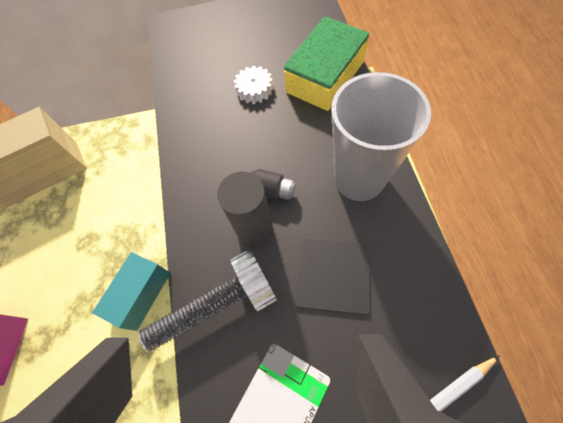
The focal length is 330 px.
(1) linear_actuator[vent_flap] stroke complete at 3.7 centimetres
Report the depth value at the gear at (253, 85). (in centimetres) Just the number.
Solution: 37.6
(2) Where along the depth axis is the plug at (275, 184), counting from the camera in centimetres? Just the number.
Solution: 31
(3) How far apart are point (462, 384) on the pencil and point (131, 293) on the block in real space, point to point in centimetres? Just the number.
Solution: 26.6
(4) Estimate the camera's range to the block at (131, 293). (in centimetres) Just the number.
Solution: 27.1
